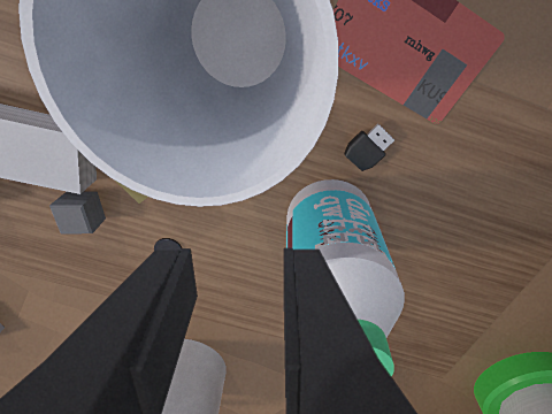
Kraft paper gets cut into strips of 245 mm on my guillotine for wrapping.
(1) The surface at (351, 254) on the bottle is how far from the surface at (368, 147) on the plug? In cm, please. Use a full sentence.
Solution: Going straight from the surface at (368, 147) on the plug to the surface at (351, 254) on the bottle covers 7.8 cm.
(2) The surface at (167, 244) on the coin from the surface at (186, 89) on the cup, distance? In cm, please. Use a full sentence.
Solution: Taking depth into account, the surface at (167, 244) on the coin and the surface at (186, 89) on the cup are 12.7 cm apart.
